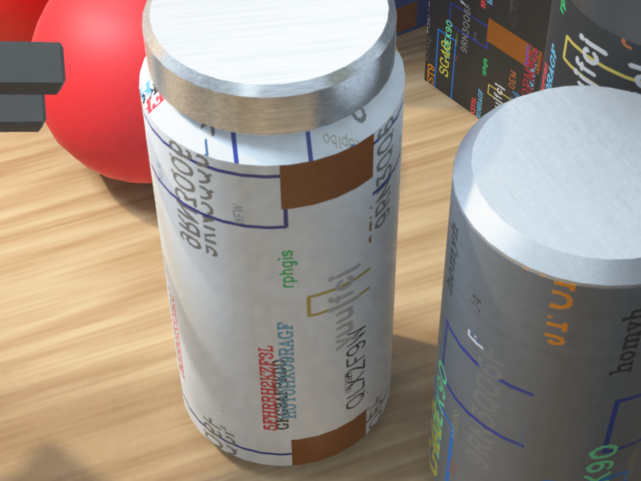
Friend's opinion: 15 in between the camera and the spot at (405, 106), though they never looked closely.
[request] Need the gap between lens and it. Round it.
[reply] About 20 in from the camera.
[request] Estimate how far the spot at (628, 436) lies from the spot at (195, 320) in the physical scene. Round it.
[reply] Around 5 in, point to point.
